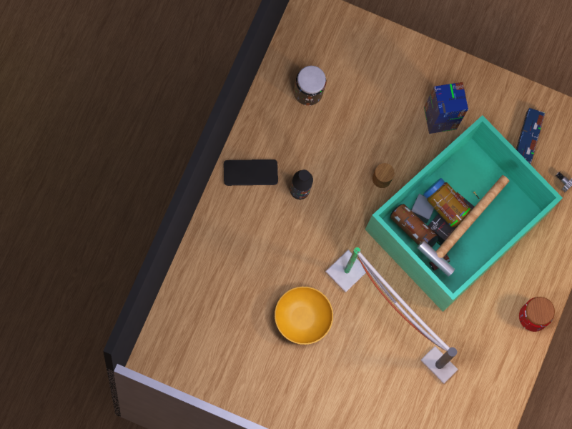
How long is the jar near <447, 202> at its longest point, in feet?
Roughly 0.4 feet
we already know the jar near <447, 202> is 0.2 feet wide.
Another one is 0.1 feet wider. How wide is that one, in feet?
0.3 feet
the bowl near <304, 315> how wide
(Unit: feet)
Roughly 0.5 feet
